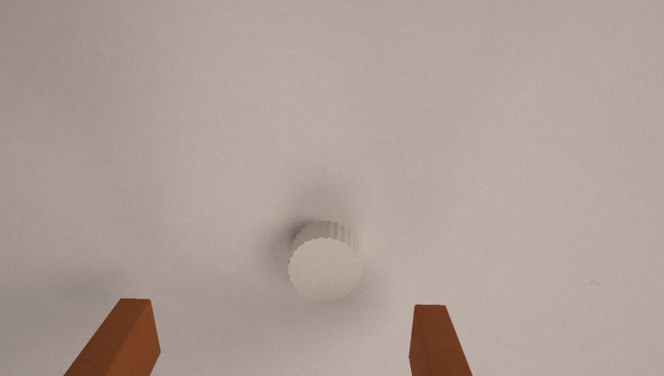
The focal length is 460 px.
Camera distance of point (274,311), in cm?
14.8
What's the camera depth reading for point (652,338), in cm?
15
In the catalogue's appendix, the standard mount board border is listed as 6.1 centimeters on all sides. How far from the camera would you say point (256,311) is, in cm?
14.8
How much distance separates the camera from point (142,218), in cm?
13.8
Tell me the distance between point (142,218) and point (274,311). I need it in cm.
5
